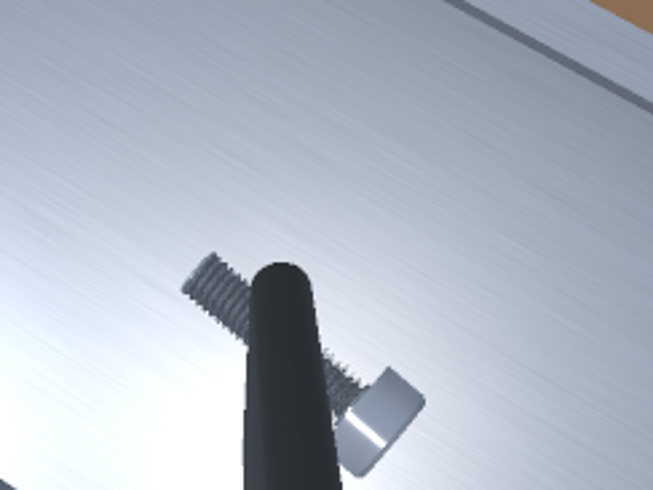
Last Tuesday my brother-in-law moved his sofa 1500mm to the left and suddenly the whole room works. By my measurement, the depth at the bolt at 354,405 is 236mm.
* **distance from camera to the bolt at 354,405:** 236mm
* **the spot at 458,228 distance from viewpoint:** 251mm
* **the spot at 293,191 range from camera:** 254mm
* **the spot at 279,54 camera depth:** 254mm
